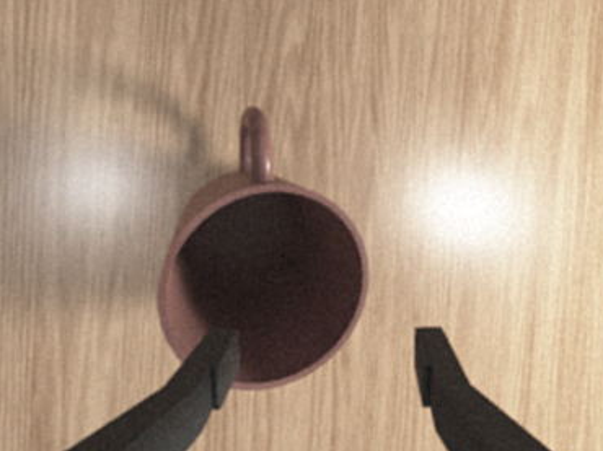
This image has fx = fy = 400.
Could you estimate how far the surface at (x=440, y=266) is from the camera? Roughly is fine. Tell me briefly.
The camera is separated from the surface at (x=440, y=266) by 32 cm.
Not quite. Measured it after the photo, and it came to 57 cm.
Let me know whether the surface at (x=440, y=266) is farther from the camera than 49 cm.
Yes
